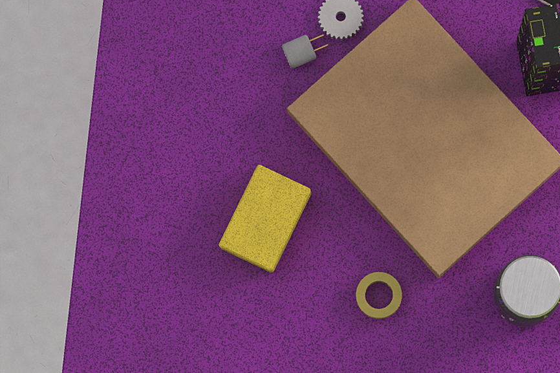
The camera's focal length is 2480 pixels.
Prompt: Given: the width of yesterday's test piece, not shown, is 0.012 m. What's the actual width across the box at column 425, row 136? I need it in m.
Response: 0.26 m.

